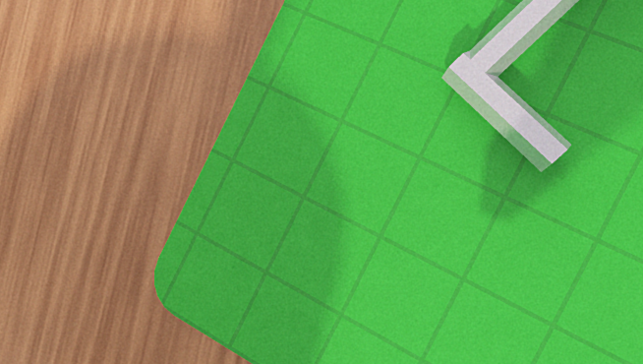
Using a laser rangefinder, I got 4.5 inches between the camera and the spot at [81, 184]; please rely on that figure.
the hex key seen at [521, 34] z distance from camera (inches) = 3.7
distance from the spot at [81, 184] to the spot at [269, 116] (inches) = 1.6
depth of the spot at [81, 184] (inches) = 4.5
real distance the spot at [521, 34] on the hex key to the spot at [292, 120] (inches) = 1.6
